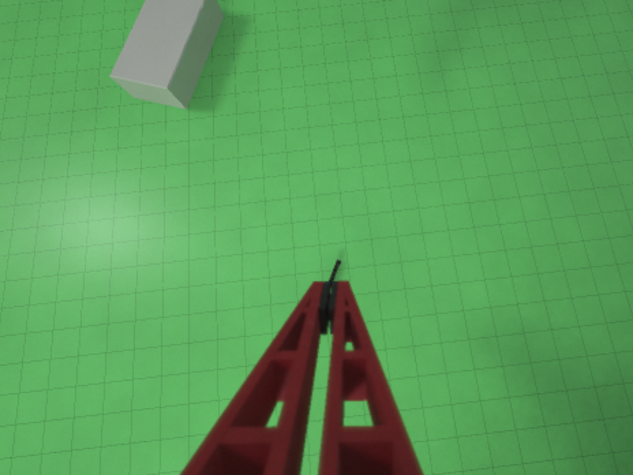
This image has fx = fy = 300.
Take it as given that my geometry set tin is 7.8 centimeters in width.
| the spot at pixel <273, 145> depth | 22.7 centimeters |
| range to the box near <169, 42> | 22.1 centimeters |
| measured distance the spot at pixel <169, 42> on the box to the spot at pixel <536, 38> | 28.1 centimeters |
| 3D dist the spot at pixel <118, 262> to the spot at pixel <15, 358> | 8.4 centimeters |
